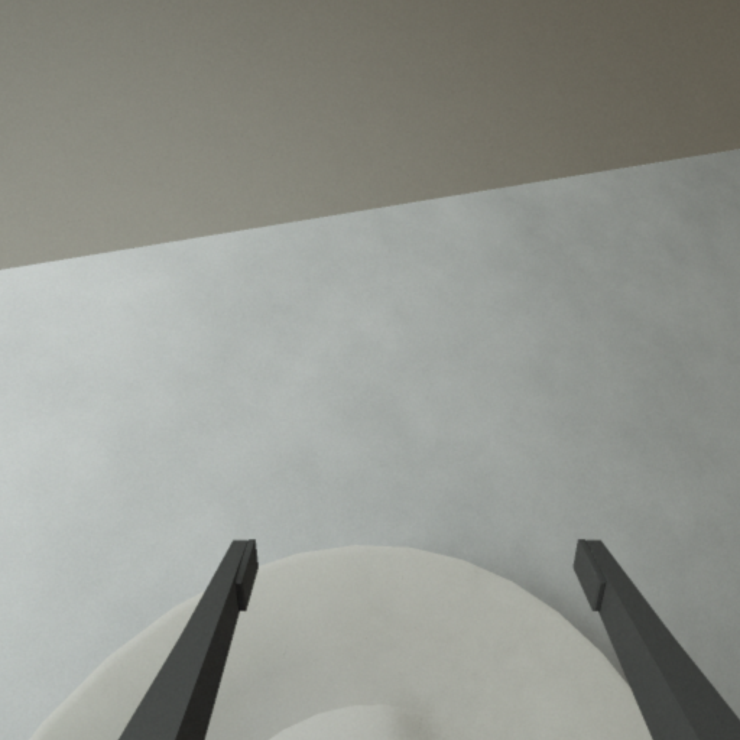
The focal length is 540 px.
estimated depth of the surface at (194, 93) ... 1.429 m
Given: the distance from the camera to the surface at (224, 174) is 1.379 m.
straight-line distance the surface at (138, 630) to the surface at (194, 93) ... 1.583 m
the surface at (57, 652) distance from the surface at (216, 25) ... 1.856 m
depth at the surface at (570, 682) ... 0.211 m
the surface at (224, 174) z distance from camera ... 1.379 m
